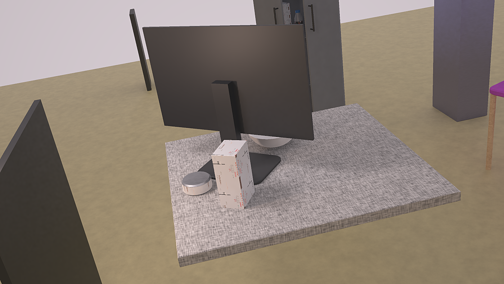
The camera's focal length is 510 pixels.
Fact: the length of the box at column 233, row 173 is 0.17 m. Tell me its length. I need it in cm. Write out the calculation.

Physical size ≈ 17.0 cm (your figure)
There's nothing to calculate: the length is 17.0 cm.
